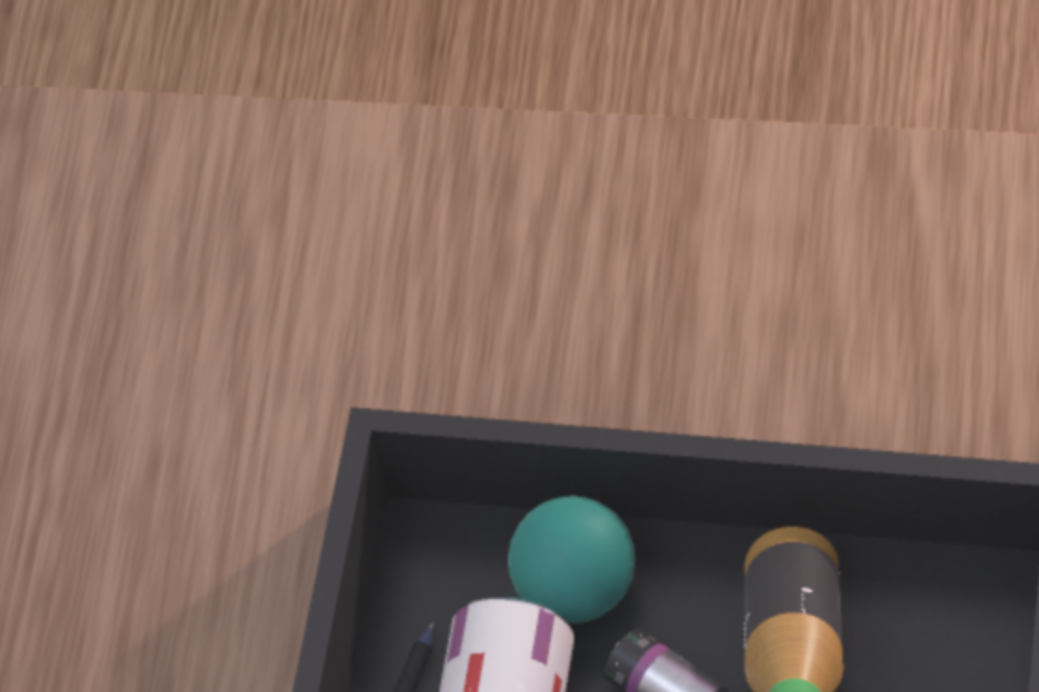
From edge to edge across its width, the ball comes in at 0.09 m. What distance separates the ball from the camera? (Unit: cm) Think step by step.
Physical size ≈ 9.0 cm (your figure)
Endpoints: (517, 527), (628, 587)
Apparent size = sqrt((628 - 517)^2 + (587 - 527)^2) = 126 px
Focal length ≈ 3920 px
Distance from the camera = focal length * physical size / apparent size = 3920 * 9.0 / 126 = 280.0 cm
